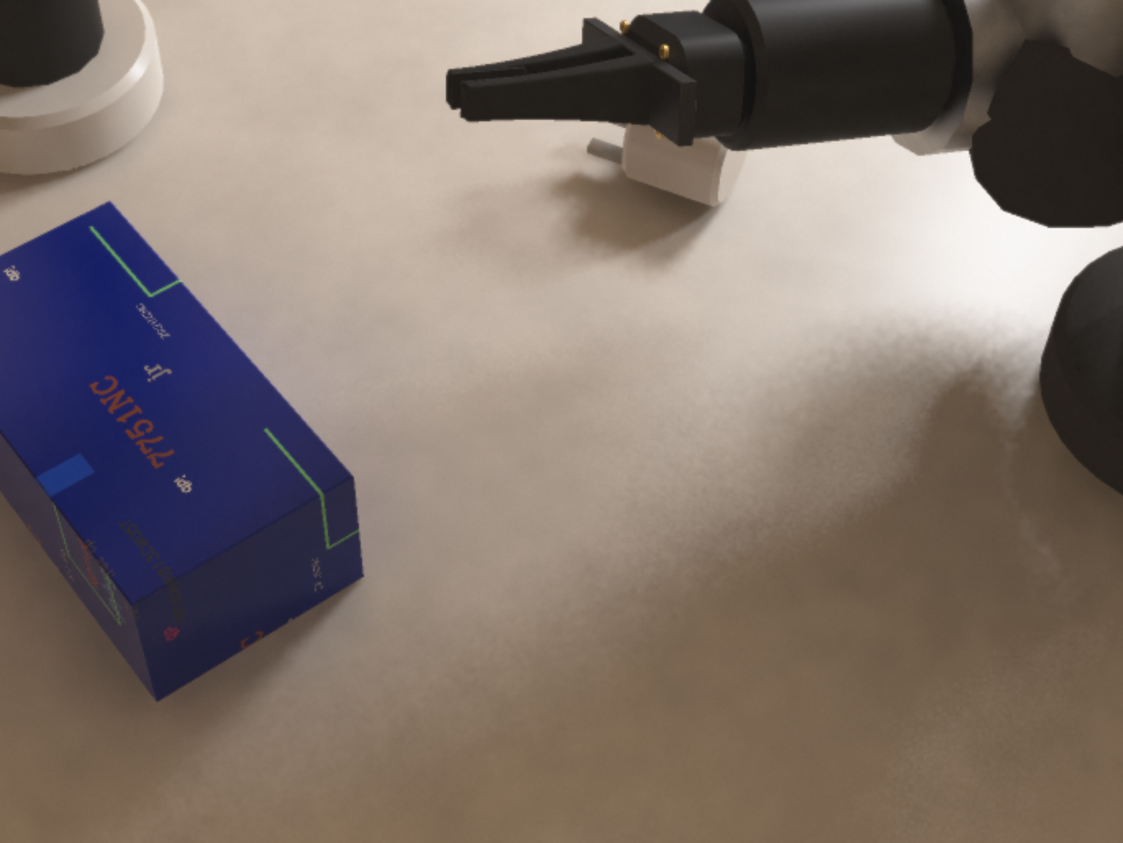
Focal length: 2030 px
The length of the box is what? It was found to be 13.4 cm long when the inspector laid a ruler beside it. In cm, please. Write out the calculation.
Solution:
Physical span = 13.4 cm (from the question)
There's nothing to calculate: the length is 13.4 cm.
